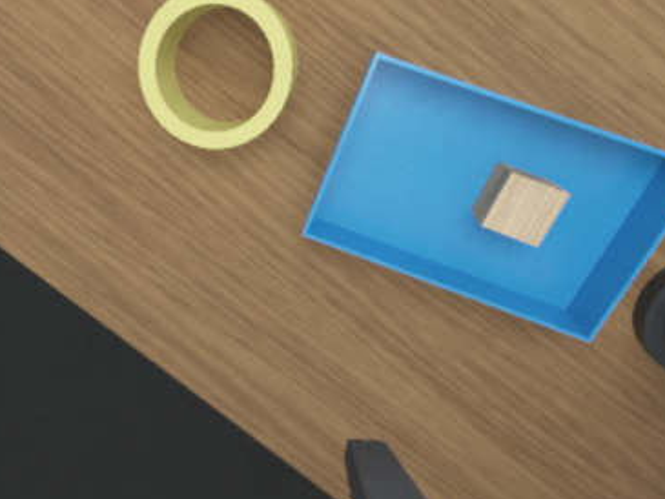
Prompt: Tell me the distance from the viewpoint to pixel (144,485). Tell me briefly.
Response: Maybe 153.6cm.

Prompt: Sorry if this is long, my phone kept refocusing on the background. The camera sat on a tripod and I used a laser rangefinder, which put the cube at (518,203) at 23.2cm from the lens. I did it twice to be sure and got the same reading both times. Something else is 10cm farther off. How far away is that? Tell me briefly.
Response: It works out to 33.2cm.

